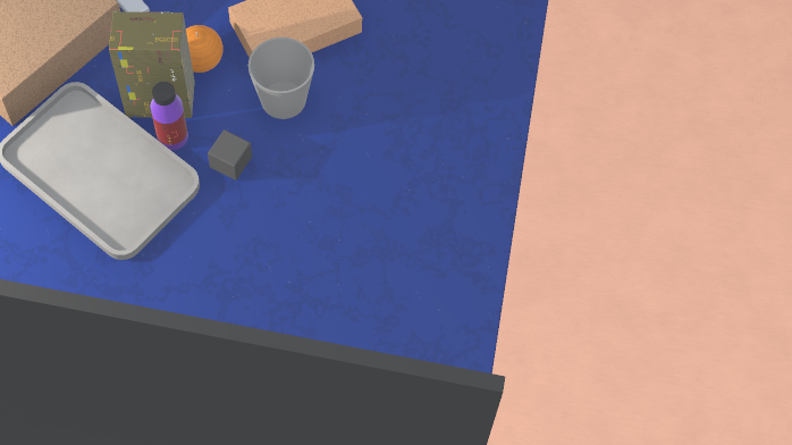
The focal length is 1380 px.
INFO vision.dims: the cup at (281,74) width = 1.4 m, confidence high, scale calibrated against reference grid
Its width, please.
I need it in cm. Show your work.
1.4 m can't be right, so I'll go by the picture.
Distance from the camera: about 192.2 cm
Opposite edges: (251, 78), (311, 78)
Size in the image = 311 - 251 = 60 px
Real size = distance from the camera * size in the image / focal length = 192.2 * 60 / 1380 = 8.4 cm
